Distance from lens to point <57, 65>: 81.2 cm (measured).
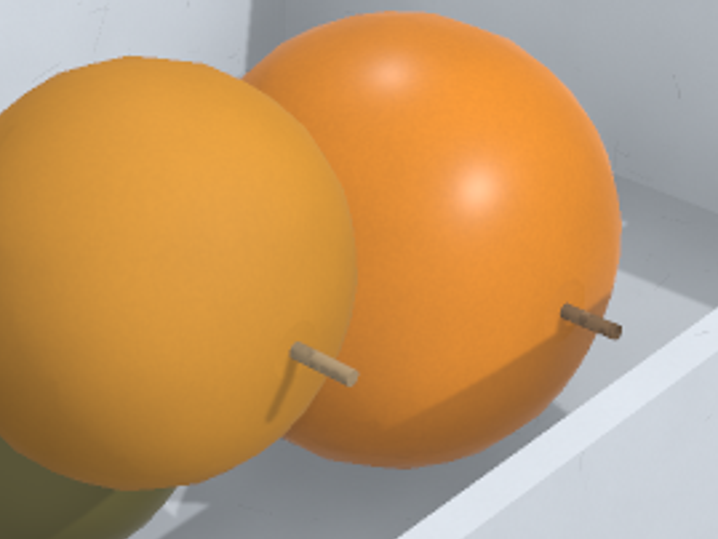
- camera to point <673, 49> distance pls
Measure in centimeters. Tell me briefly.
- The camera is separated from point <673, 49> by 79.3 cm.
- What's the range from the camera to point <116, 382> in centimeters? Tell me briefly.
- The camera depth at point <116, 382> is 57.6 cm.
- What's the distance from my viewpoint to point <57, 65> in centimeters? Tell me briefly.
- The camera is separated from point <57, 65> by 81.2 cm.
